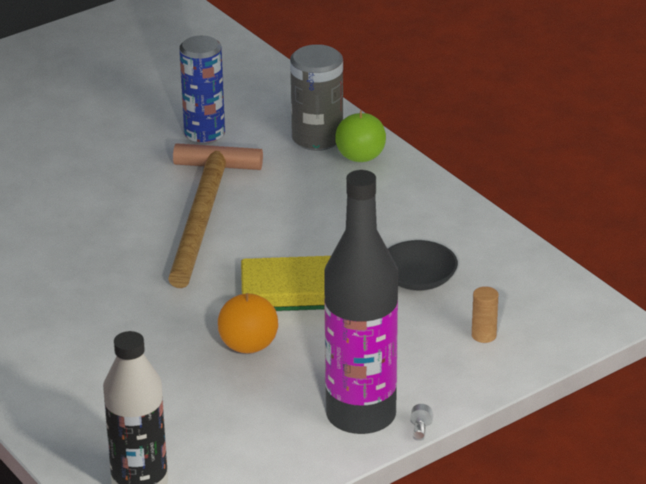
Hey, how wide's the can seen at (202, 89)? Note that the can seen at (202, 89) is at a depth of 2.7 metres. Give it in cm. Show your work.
Distance from the camera = 270.0 cm, as given
Opposite edges: (181, 90), (222, 88)
Span in the image = √((222 − 181)² + (90 − 88)²) = 41 px
Focal length ≈ 2130 px
Physical span = distance from the camera × span in the image / focal length = 270.0 × 41 / 2130 = 5.2 cm
